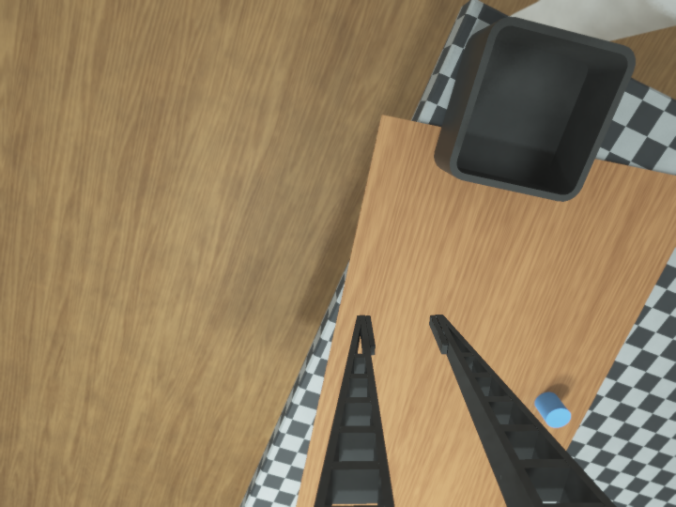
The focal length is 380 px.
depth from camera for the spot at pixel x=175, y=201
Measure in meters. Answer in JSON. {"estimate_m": 0.932}
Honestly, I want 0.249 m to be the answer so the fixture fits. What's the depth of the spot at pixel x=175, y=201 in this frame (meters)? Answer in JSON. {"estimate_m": 0.932}
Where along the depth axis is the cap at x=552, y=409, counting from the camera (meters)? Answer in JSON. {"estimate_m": 0.347}
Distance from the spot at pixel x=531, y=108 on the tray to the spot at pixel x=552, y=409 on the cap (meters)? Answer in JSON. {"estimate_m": 0.261}
